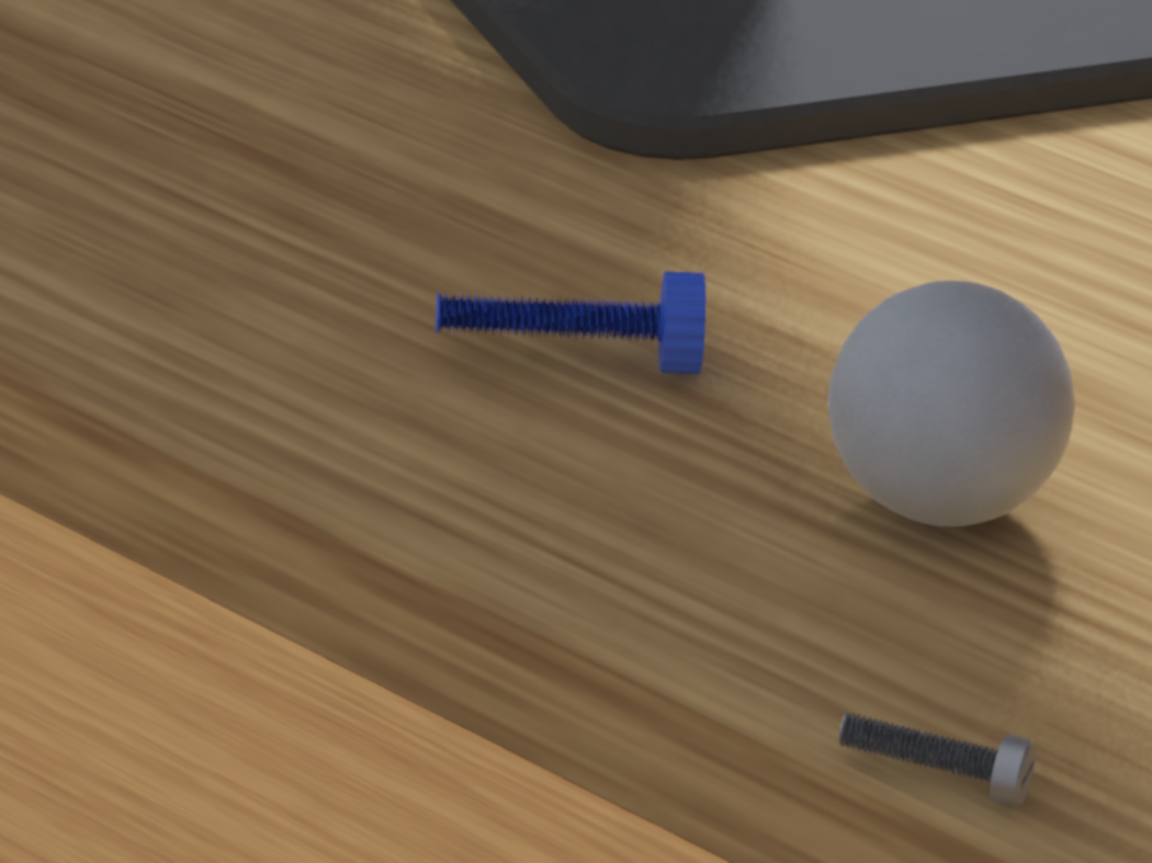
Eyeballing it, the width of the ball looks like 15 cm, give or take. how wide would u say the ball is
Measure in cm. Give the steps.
Distance: about 87.5 cm
Opposite edges: (830, 423), (1071, 383)
Size in pixels = sqrt((1071 - 830)^2 + (423 - 383)^2) = 244 px
Focal length: about 4930 px
True size = distance * size in pixels / focal length = 87.5 * 244 / 4930 = 4.3 cm
